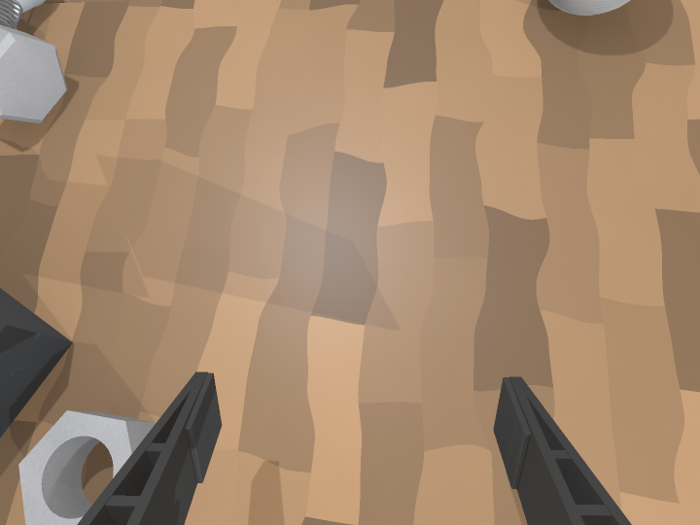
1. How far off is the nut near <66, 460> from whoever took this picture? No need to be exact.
The depth is 14 cm.
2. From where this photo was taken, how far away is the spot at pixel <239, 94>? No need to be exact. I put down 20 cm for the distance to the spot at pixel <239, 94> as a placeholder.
About 19 cm.
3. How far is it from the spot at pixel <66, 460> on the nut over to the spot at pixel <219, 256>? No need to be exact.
Approximately 8 cm.
